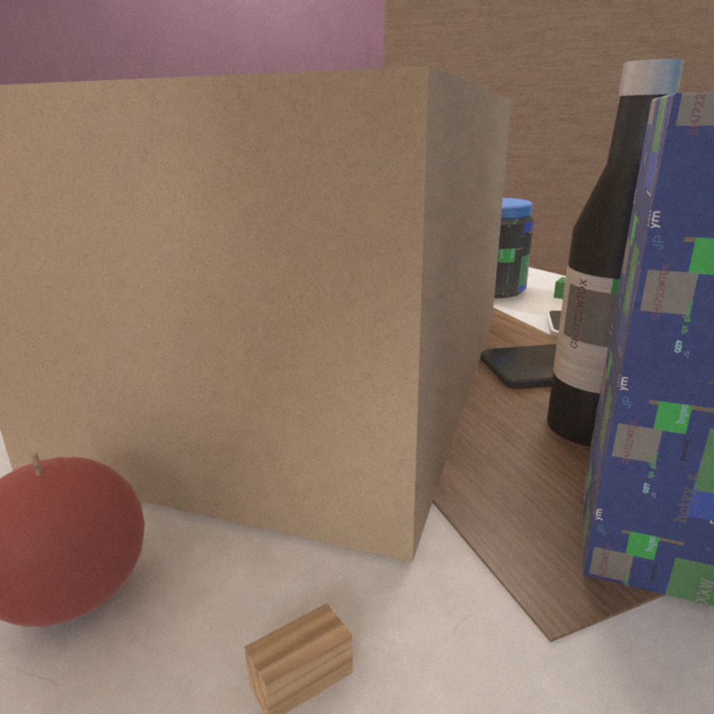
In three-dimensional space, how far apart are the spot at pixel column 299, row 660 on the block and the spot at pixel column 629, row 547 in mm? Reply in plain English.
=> Somewhere around 155 mm.
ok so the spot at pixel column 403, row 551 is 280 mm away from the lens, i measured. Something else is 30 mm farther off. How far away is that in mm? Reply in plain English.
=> That would be 310 mm.
